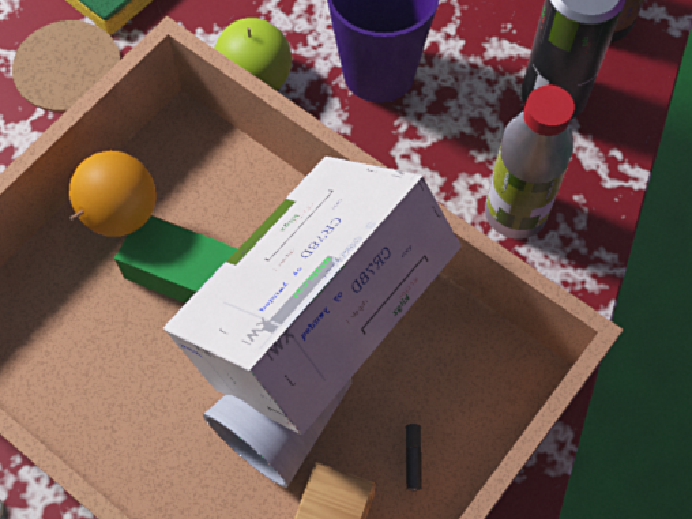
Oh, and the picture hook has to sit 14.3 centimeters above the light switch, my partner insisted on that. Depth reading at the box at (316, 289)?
Somewhere near 61.9 centimeters.
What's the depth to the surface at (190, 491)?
71.1 centimeters from the camera.
